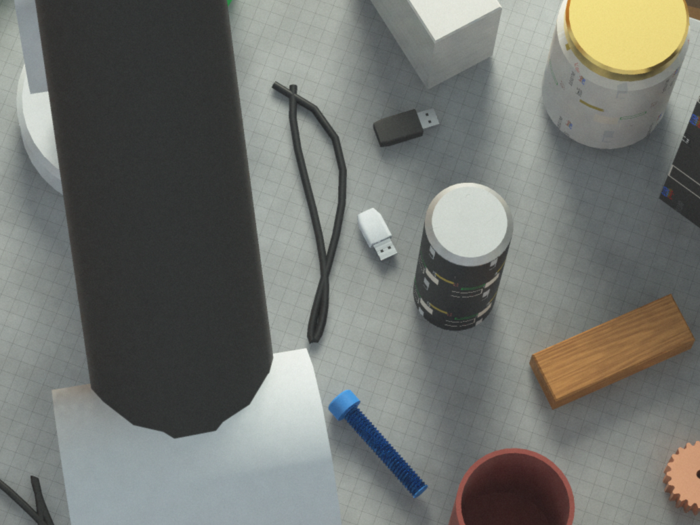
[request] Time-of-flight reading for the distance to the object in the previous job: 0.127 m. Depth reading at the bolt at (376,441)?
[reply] 1.744 m
